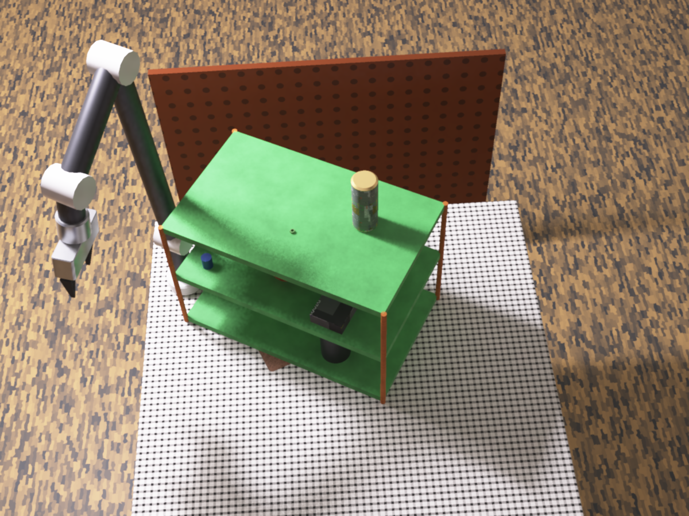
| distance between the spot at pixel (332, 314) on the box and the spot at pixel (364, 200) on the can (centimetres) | 27 |
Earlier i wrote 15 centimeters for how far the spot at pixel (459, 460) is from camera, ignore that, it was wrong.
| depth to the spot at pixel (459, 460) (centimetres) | 204 |
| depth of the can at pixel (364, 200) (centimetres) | 190 |
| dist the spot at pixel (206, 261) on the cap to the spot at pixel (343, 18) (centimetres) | 211 |
